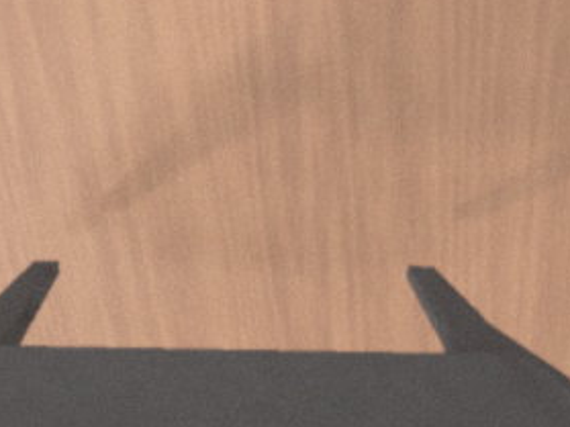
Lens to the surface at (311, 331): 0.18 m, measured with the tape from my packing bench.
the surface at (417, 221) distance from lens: 0.164 m.
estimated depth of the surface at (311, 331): 0.18 m.
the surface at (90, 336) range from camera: 0.174 m.
